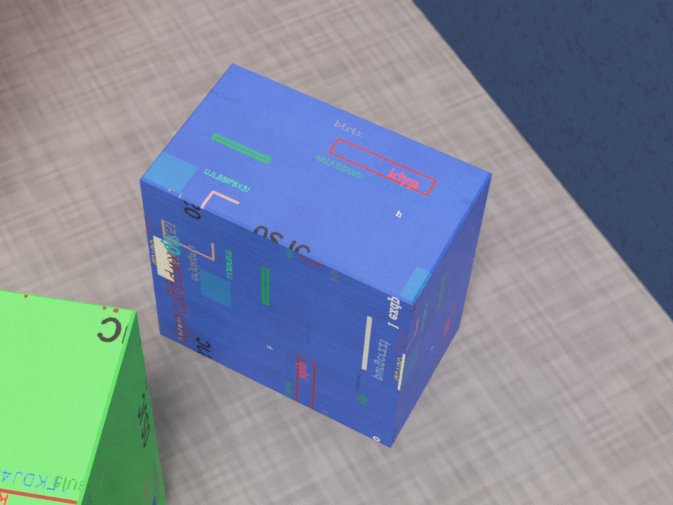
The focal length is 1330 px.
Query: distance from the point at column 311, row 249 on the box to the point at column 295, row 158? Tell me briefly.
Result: About 3.4 cm.
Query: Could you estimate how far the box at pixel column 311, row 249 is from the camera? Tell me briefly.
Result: Approximately 38.6 cm.
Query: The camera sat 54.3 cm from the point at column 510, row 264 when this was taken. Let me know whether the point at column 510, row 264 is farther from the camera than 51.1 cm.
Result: yes
